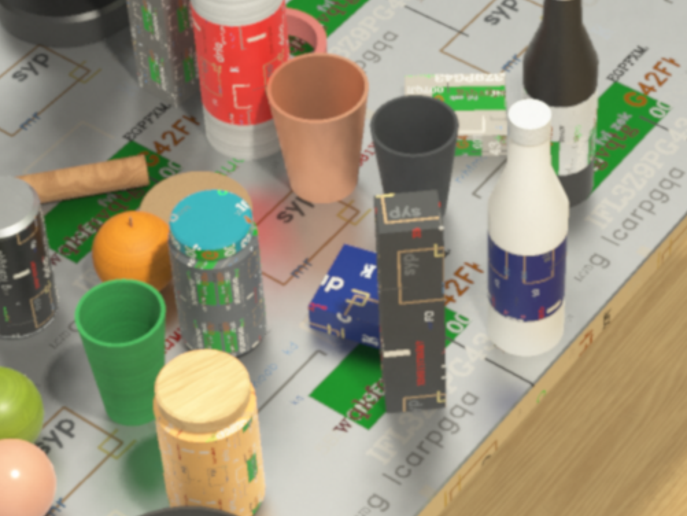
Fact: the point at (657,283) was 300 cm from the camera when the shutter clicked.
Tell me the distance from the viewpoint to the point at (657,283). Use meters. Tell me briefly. Depth: 3 m.
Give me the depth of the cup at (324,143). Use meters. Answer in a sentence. It's 1.9 m away.
